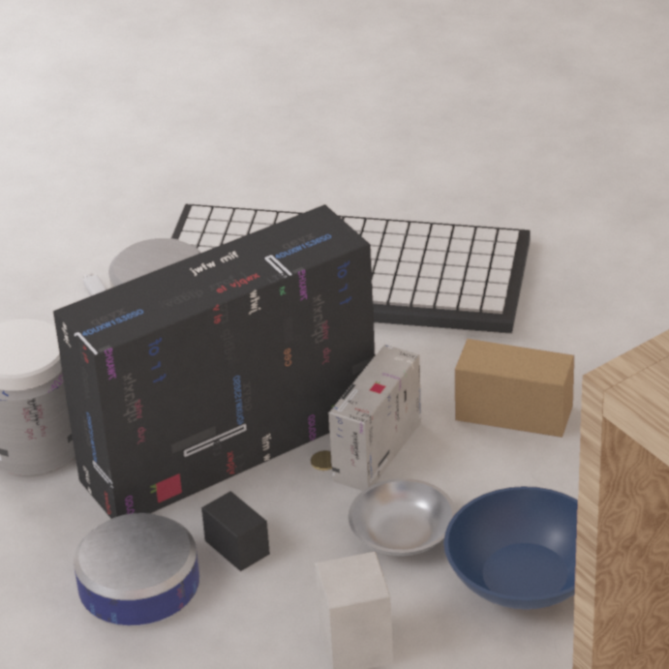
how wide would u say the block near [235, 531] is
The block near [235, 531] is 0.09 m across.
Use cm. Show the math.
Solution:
Actual size = 9.0 cm (given)
There's nothing to calculate: the width is 9.0 cm.
